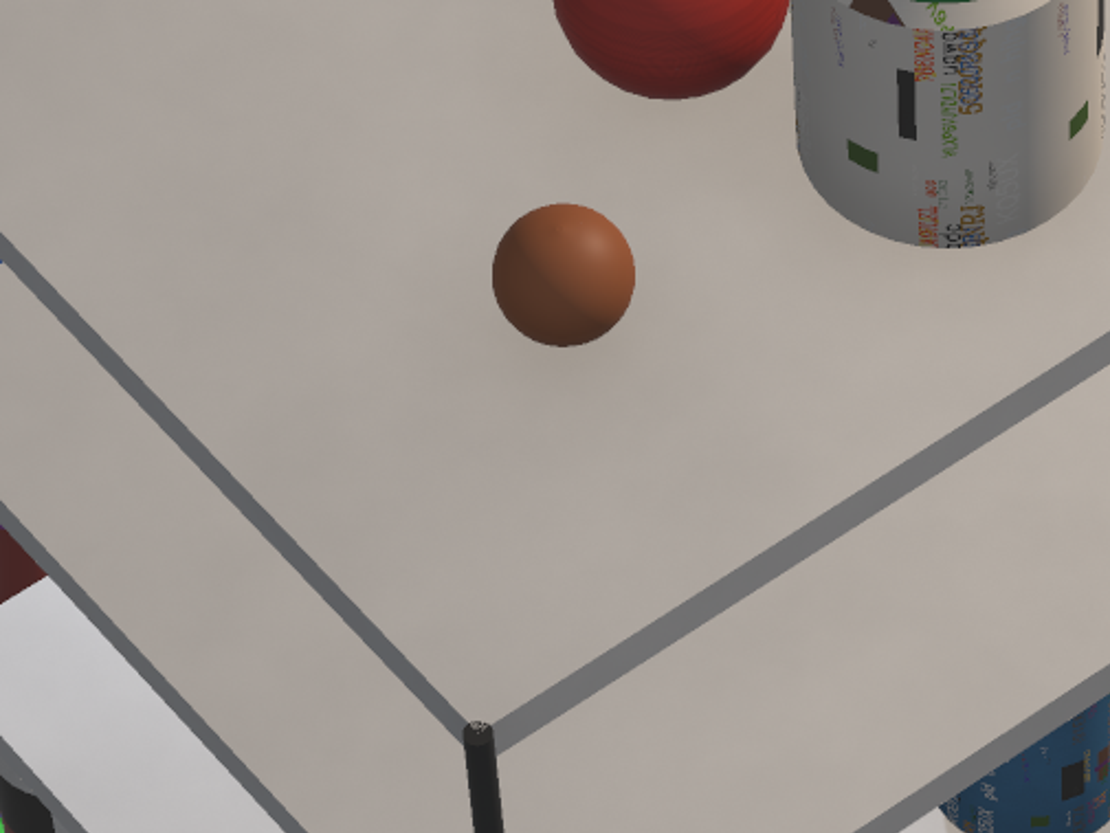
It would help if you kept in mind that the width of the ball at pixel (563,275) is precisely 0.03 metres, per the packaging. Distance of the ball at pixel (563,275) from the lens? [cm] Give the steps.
Physical size ≈ 3.0 cm (given)
Endpoints: (493, 275), (634, 275)
Apparent size = 634 − 493 = 141 px
Focal length ≈ 7110 px
Depth = focal length × physical size / apparent size = 7110 × 3.0 / 141 = 151.3 cm
